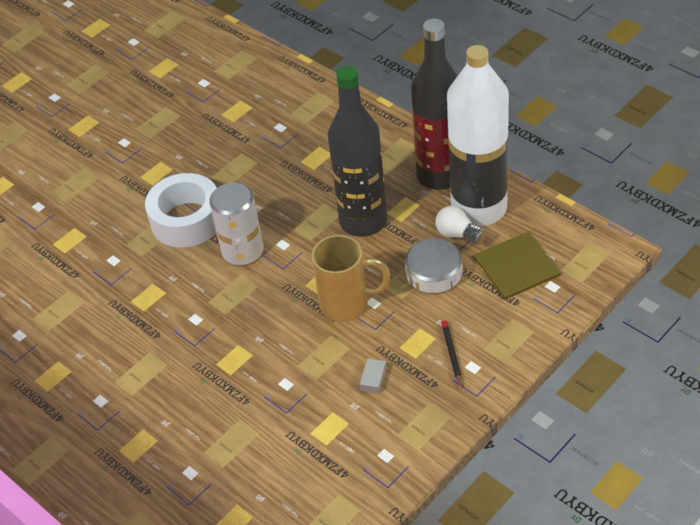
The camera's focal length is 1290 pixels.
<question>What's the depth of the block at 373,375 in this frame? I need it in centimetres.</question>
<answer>181 cm.</answer>
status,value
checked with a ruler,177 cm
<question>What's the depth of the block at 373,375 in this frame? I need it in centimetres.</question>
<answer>177 cm.</answer>
